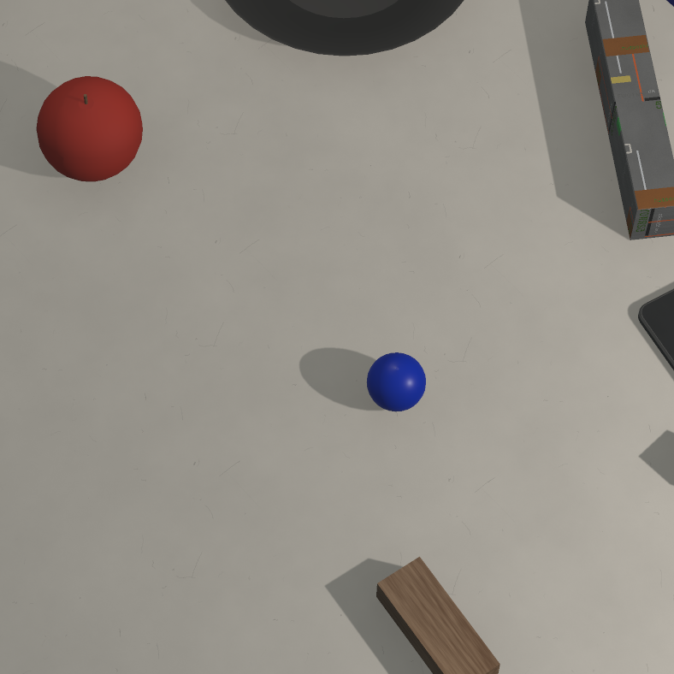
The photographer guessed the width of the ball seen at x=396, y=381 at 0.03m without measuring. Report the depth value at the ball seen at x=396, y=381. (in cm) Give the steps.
True span: about 4.2 cm
Edge pixels: (367, 381), (425, 381)
Span in pixels = 425 - 367 = 58 px
Focal length: about 2610 px
Depth = focal length * true span / span in pixels = 2610 * 4.2 / 58 = 189.0 cm
